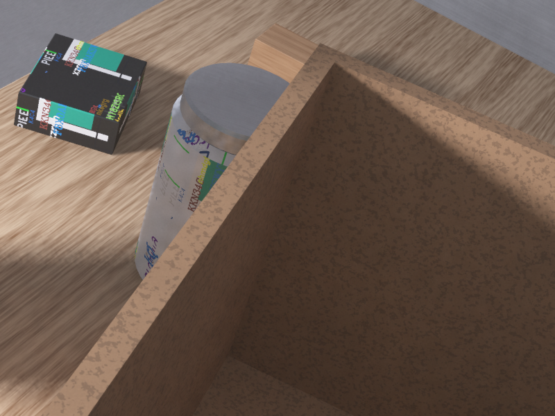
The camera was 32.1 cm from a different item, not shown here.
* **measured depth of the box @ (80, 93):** 77.5 cm.
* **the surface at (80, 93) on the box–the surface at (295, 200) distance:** 25.8 cm.
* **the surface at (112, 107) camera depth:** 77.4 cm.
